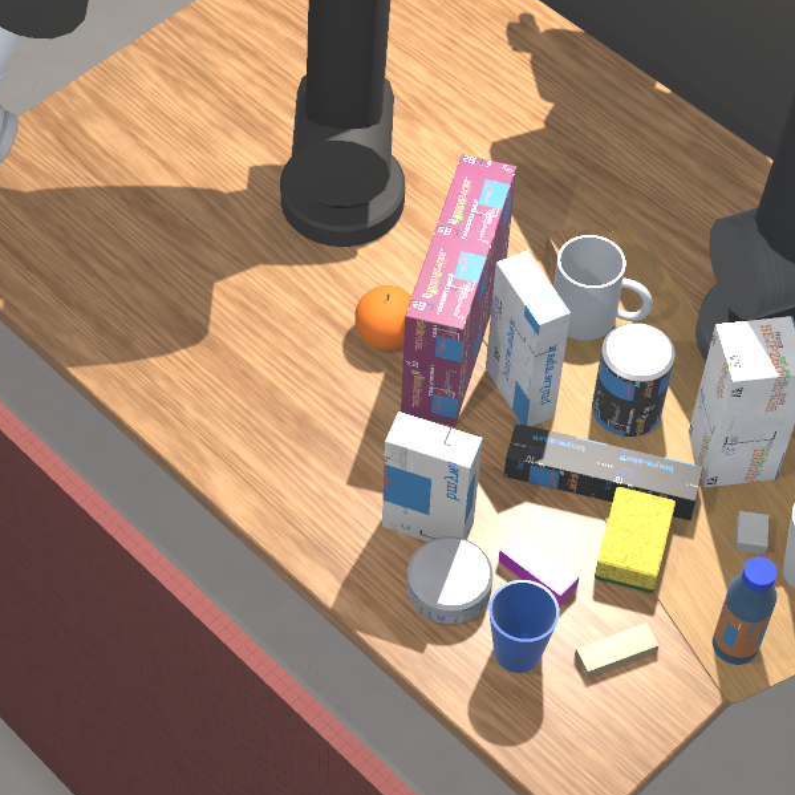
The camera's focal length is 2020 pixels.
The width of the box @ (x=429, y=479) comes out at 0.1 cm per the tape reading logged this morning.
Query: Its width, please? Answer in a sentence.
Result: I think there's been a mix-up: it looks like 0.1 m, not 0.1 cm.
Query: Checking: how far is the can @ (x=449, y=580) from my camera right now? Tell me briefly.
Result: Maybe 2 m.
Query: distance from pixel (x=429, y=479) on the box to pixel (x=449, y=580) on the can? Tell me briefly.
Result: Straight line: 0.1 m.
